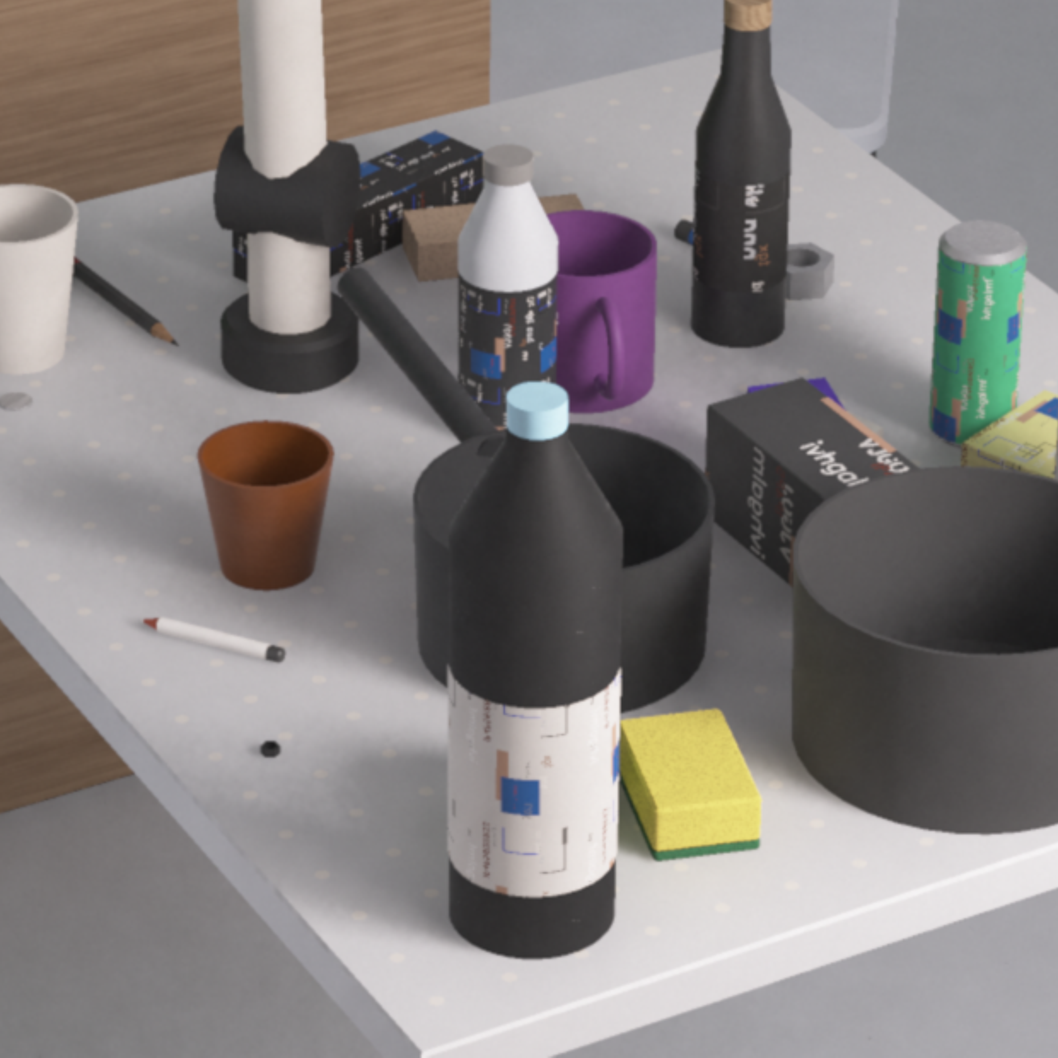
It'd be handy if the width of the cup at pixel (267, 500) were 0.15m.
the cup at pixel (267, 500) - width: 0.07m
